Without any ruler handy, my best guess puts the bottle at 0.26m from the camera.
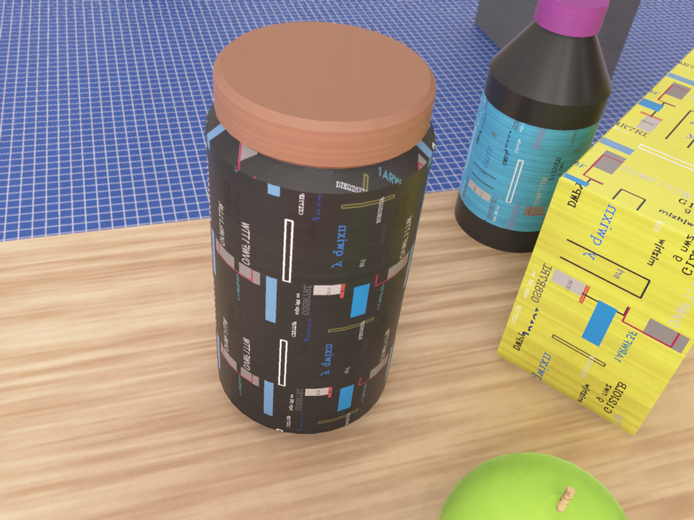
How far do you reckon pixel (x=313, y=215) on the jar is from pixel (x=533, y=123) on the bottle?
0.164m
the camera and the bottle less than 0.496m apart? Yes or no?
yes
